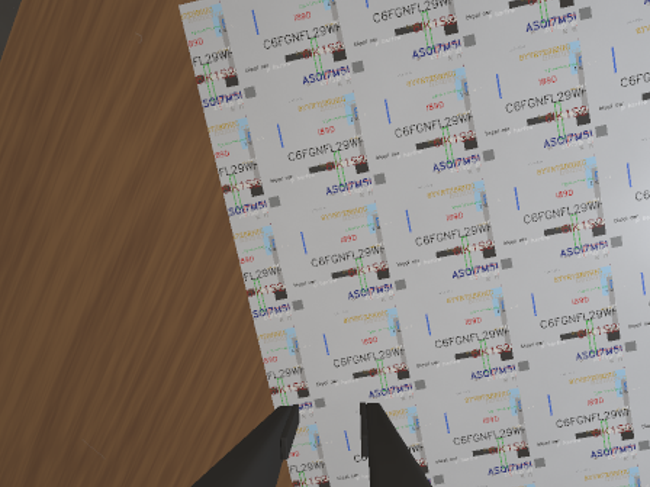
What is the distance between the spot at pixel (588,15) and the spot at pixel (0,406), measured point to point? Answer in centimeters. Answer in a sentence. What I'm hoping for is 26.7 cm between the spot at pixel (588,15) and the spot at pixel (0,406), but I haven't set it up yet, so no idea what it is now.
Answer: The 3D distance between the spot at pixel (588,15) and the spot at pixel (0,406) comes to 35.1 cm.
